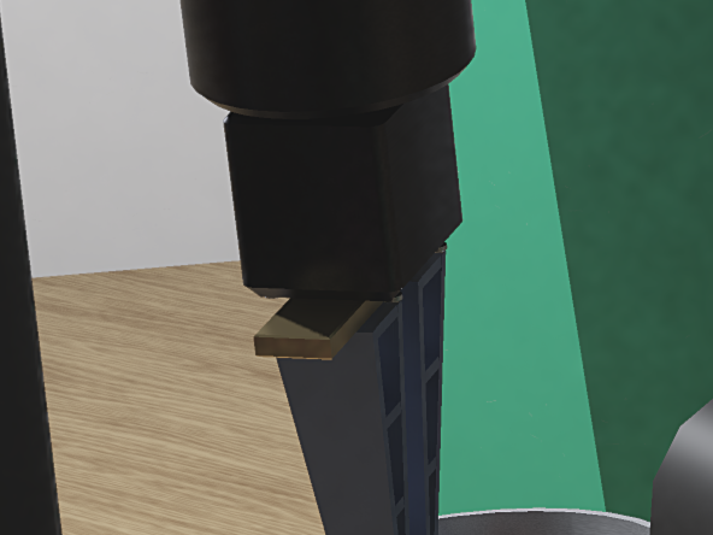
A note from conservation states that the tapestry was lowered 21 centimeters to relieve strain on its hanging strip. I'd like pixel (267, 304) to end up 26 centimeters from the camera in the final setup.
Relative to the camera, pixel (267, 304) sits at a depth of 466.7 centimeters.
